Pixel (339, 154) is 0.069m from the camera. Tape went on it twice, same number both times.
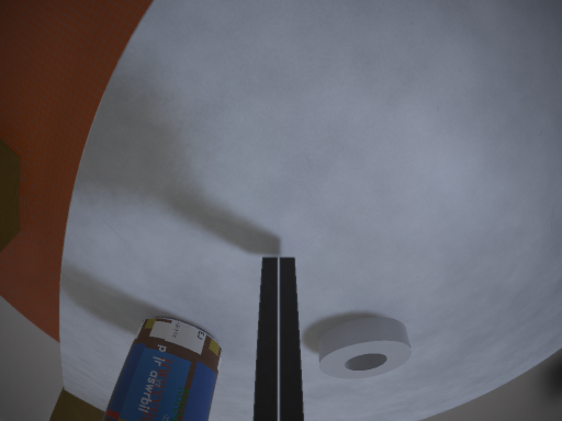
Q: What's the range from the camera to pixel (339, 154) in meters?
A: 0.069
